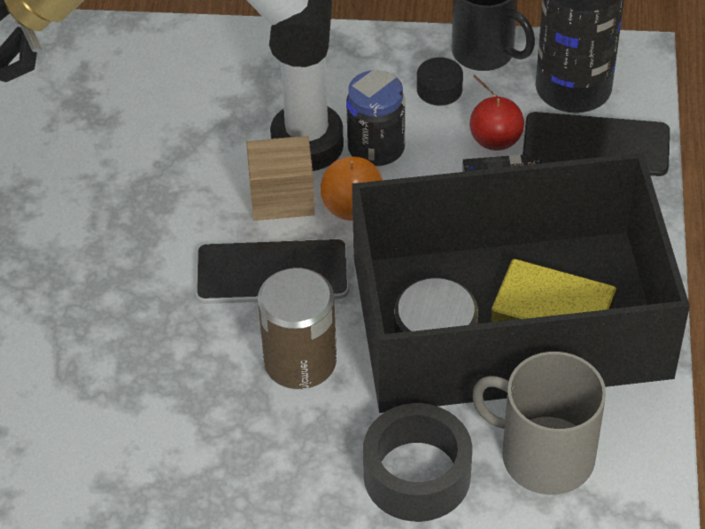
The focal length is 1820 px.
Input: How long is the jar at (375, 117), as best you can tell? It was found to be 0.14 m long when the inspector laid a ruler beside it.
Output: According to the information above, 0.14 m.
